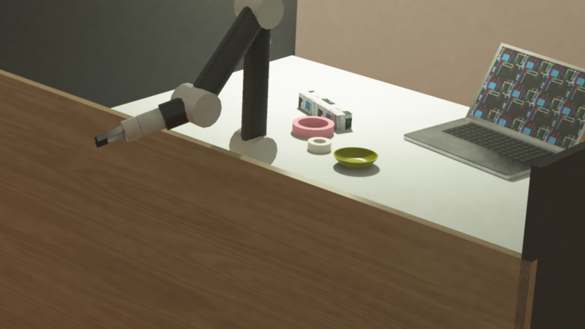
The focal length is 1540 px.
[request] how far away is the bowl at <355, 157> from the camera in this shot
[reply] Roughly 11.9 feet.
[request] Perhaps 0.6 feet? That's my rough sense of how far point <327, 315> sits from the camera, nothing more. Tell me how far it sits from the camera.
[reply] Roughly 9.7 feet.
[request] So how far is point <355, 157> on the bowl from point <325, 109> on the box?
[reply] Roughly 0.9 feet.
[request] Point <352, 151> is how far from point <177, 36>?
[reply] Roughly 2.2 feet.
